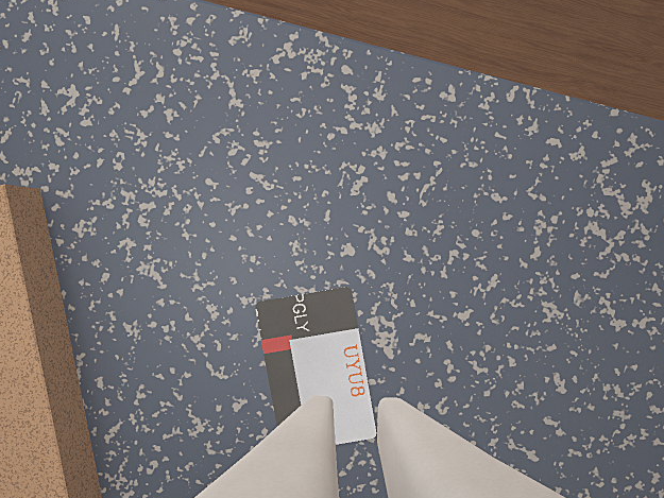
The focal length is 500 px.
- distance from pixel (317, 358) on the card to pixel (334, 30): 873 mm
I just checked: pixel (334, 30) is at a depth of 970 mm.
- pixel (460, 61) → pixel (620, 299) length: 808 mm
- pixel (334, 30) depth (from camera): 970 mm
